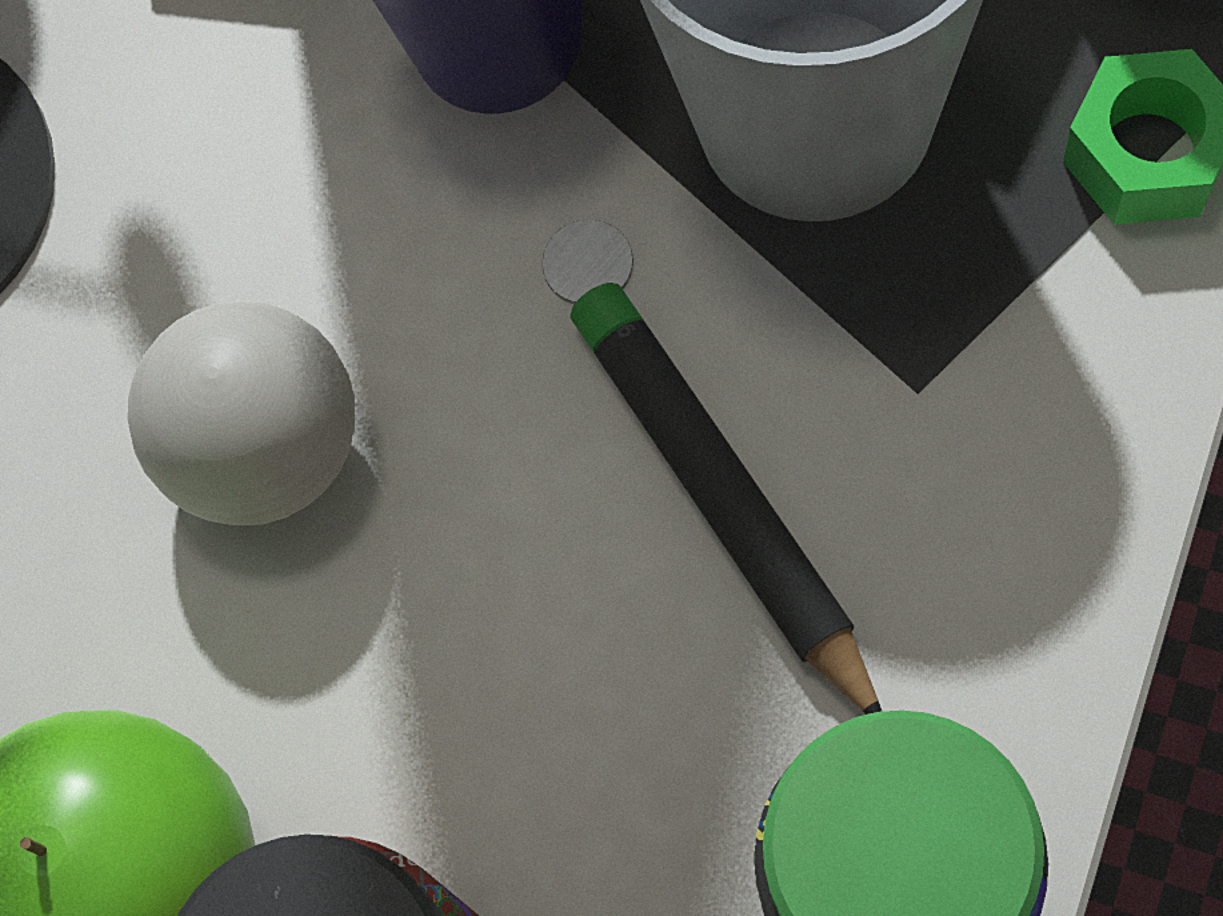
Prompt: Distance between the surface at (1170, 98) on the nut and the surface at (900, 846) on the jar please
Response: 0.238 metres.

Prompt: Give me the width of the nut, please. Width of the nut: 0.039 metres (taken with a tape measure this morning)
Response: 0.039 metres.

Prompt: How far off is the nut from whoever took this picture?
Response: 0.581 metres.

